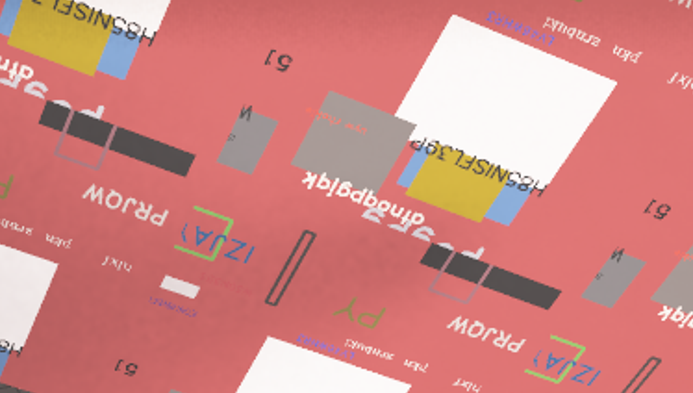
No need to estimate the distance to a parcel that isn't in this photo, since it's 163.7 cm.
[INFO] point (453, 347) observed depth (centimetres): 19.7
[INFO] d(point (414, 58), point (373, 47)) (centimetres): 0.6
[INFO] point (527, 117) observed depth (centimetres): 17.5
